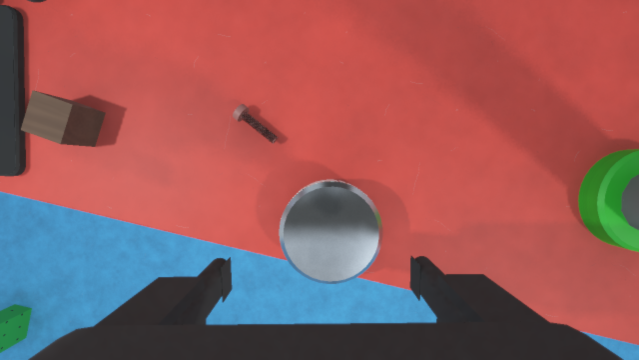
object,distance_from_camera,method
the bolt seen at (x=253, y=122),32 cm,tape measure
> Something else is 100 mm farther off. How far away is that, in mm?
420 mm
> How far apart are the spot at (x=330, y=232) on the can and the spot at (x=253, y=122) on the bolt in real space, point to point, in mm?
157 mm
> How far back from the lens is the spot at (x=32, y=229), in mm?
1580 mm
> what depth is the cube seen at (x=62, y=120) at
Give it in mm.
291 mm
